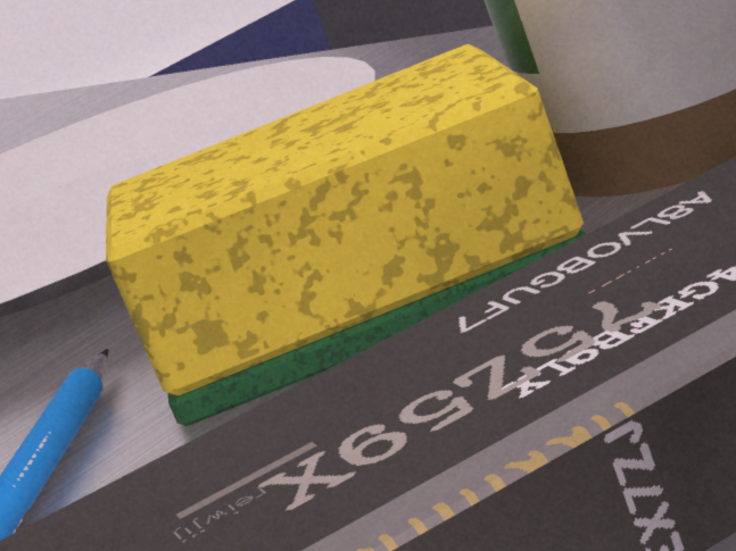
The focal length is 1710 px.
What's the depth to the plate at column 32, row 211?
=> 52.9 cm
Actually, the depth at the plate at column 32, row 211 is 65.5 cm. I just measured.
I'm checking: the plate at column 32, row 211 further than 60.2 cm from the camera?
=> yes
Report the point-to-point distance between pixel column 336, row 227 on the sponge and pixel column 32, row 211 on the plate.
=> 29.2 cm
